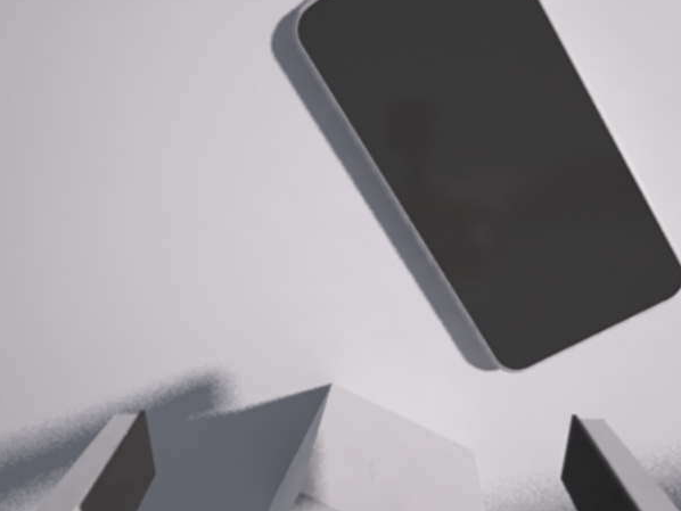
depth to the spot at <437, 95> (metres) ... 0.16
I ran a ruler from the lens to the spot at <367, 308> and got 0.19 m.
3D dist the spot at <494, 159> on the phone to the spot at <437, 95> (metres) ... 0.03
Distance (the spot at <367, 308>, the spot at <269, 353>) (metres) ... 0.04
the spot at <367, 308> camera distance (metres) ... 0.19
